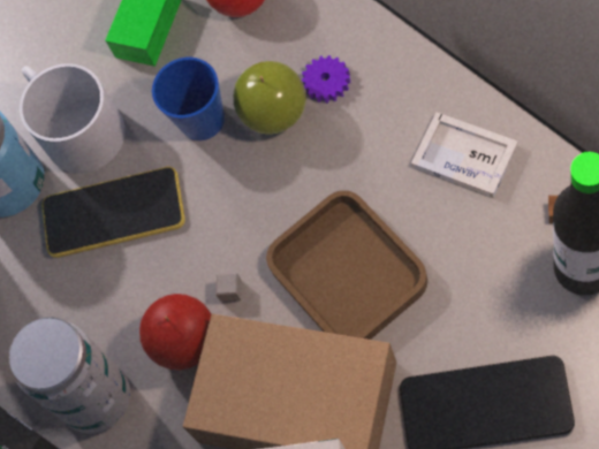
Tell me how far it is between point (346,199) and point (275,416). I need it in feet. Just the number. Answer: 0.8
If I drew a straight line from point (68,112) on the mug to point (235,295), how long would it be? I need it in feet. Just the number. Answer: 1
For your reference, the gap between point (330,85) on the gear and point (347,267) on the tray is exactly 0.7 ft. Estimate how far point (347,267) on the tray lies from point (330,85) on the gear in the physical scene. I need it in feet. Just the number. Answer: 0.7
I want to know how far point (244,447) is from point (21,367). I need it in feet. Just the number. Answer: 0.8
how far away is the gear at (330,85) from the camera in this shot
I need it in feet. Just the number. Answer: 5
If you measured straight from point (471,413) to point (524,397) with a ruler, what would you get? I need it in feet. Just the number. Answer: 0.2
